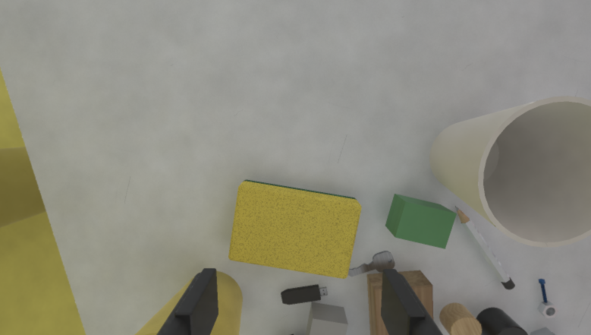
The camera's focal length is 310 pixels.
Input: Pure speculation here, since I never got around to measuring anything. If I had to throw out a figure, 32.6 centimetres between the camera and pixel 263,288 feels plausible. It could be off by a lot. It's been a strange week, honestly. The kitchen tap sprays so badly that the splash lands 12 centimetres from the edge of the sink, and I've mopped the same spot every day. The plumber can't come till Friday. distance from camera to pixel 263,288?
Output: Depth: 29.6 centimetres.
